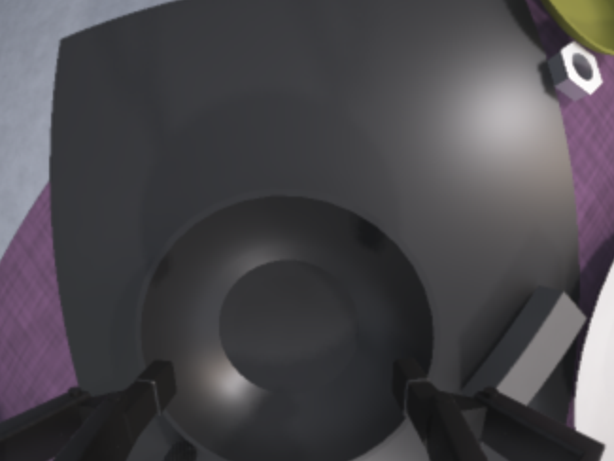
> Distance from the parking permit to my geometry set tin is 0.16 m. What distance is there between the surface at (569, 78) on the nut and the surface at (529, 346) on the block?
Around 0.159 m, point to point.
